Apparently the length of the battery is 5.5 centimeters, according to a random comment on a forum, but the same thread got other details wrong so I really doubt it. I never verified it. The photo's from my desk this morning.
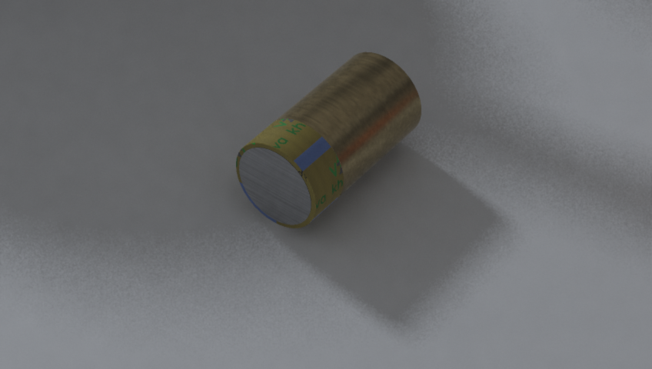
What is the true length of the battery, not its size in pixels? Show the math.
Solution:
Distance from the camera ~ 61.8 cm
Opposite edges: (253, 205), (404, 71)
Span in the image = sqrt((404 - 253)**2 + (205 - 71)**2) = 202 px
Focal length ~ 1850 px
Physical span = distance from the camera * span in the image / focal length = 61.8 * 202 / 1850 = 6.7 cm
